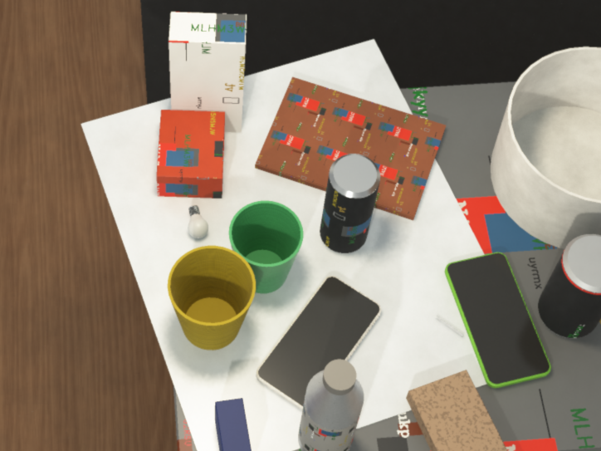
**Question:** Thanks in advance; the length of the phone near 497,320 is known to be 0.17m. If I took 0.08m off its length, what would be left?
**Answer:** Going by the figure you gave, it's 0.09m.

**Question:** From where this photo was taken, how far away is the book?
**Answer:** Depth: 1.78m.

